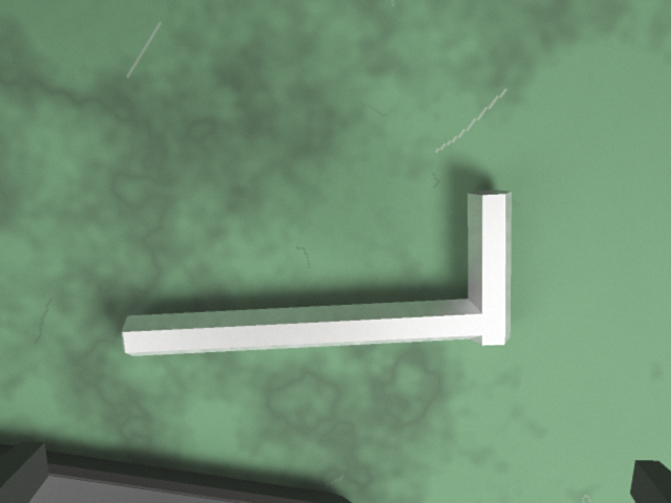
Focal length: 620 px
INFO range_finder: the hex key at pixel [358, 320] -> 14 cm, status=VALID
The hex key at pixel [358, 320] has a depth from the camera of 14 cm.
